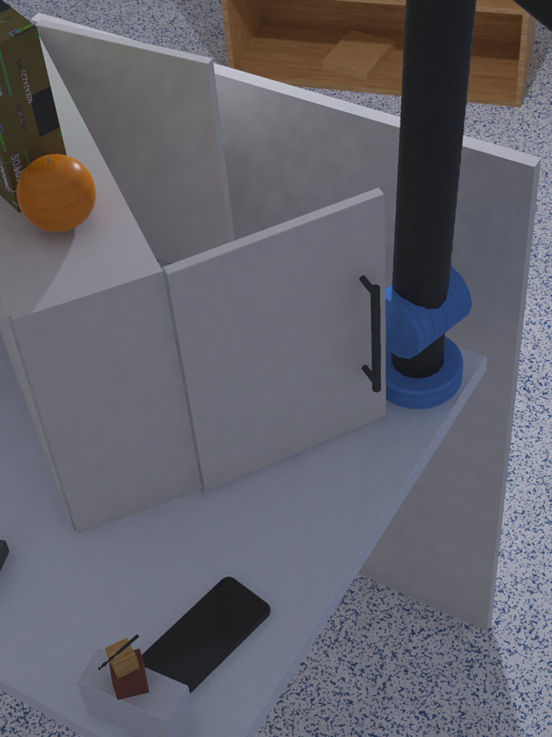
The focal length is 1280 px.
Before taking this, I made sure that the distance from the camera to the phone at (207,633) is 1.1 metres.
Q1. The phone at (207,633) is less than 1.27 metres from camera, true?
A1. Yes

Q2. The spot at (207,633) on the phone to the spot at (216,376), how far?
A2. 0.22 metres

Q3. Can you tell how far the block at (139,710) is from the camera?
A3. 1.01 metres

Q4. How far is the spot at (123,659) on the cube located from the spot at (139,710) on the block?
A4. 0.05 metres

